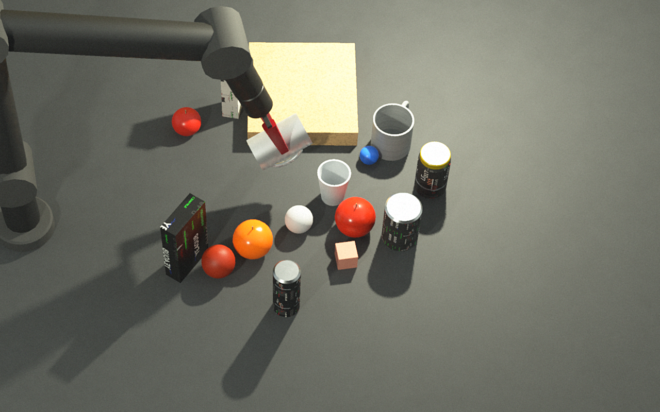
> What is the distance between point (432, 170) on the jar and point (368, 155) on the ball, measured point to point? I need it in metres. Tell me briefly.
Approximately 0.16 meters.
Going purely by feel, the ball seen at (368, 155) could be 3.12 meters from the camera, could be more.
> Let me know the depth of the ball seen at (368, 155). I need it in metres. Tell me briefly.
2.88 meters, roughly.
